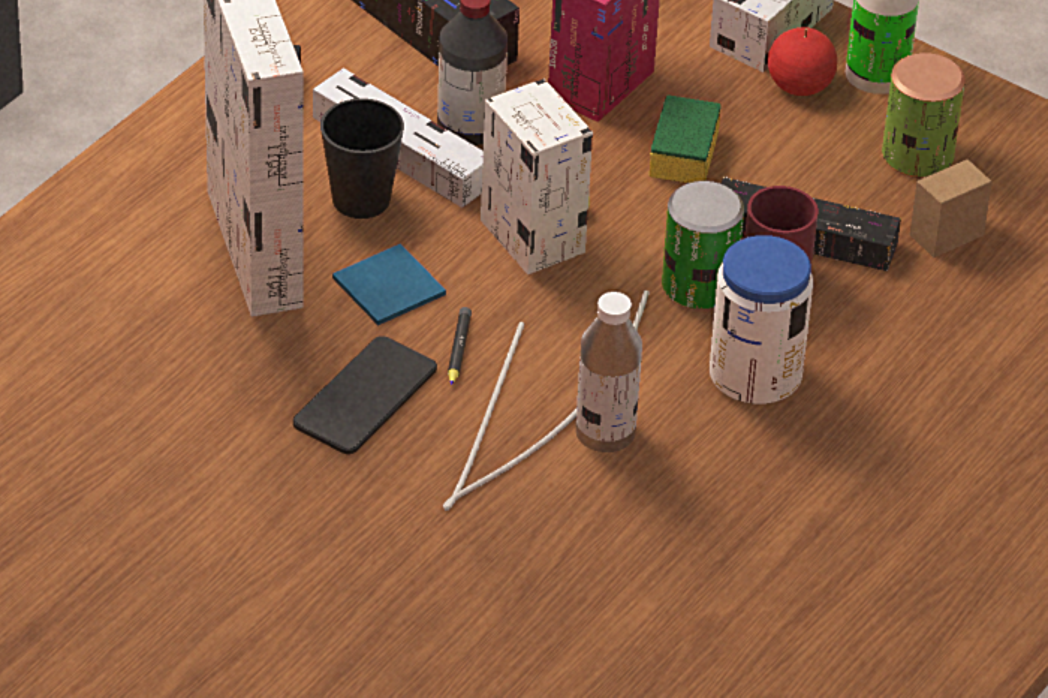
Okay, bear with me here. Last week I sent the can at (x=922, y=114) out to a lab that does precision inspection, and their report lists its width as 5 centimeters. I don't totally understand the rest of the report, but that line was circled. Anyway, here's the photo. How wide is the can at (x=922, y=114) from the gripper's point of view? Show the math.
Real size ~ 5.0 cm (from the question)
So the width is 5.0 cm.
